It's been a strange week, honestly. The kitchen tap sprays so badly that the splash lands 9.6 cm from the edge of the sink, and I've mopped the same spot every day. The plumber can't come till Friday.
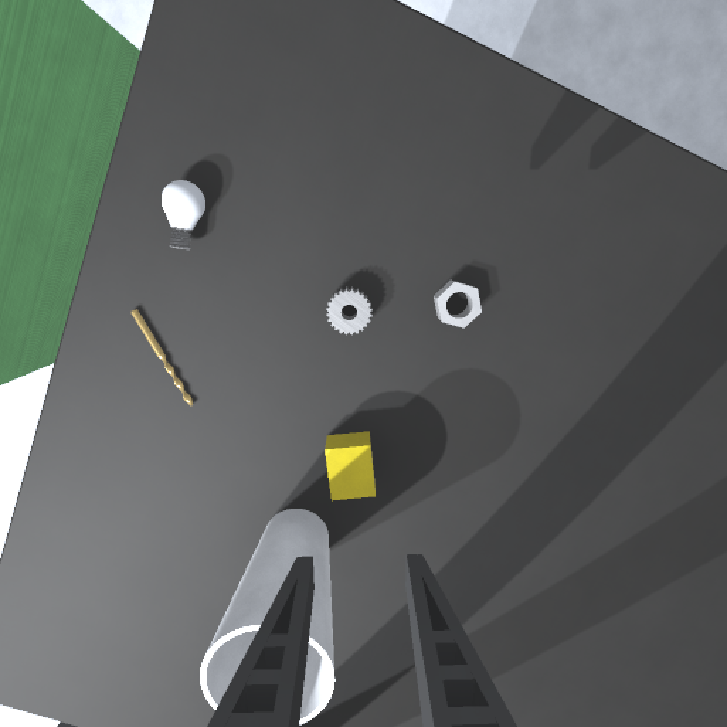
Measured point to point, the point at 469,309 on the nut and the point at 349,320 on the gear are 7.6 cm apart.
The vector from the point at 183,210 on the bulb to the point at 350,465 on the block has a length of 18.3 cm.
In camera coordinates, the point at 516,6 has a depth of 102.8 cm.
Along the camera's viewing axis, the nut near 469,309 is 28.9 cm out.
